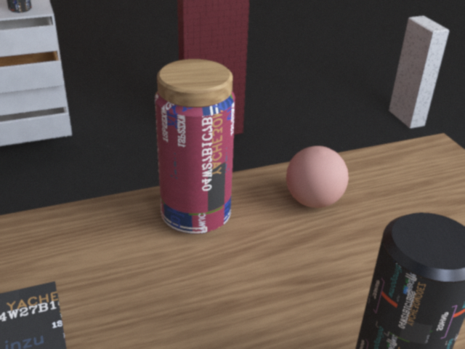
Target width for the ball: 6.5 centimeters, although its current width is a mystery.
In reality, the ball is 5.4 centimeters wide.
